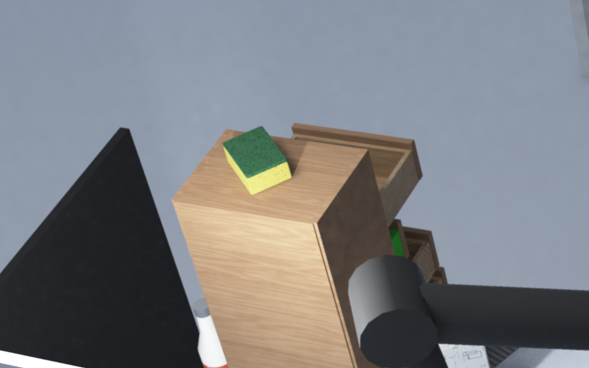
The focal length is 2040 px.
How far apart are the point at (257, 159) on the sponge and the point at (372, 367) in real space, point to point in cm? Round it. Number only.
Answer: 41
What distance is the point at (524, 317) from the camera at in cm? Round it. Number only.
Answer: 274
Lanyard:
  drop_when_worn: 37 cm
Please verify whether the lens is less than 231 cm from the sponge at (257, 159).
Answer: Nope.
